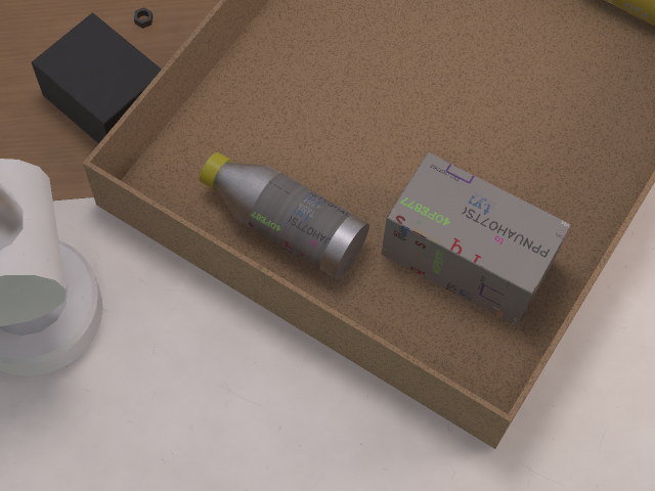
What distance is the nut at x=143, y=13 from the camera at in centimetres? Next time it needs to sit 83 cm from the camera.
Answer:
113 cm
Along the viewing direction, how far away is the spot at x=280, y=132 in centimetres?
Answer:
108 cm
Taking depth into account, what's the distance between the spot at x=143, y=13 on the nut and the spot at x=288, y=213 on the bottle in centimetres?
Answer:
28 cm
